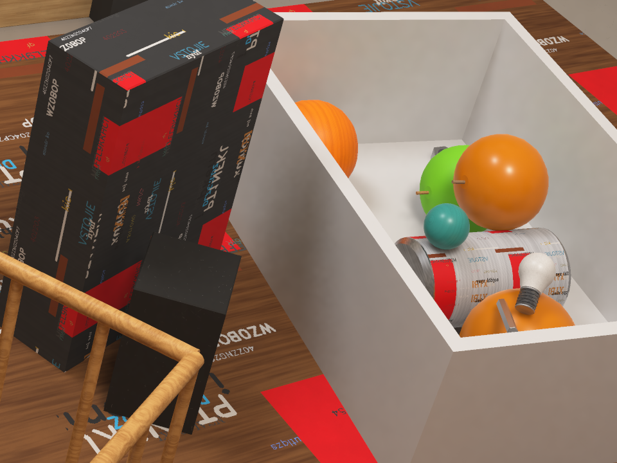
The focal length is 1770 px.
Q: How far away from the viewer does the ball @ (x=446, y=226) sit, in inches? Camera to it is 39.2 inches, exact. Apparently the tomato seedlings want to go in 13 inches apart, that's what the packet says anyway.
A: 39.2 inches.
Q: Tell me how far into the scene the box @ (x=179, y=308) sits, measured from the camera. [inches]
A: 34.5 inches.
